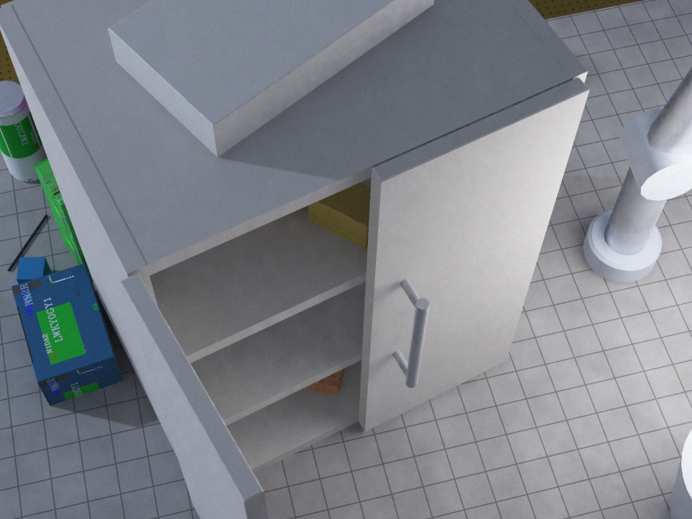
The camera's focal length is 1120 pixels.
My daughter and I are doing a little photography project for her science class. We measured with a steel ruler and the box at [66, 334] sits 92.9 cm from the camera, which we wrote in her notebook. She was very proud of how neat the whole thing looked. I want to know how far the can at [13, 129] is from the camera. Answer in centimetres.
99.3

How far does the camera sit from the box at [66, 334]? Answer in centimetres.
92.9

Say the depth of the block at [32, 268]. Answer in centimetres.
99

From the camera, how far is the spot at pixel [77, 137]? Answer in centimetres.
63.6

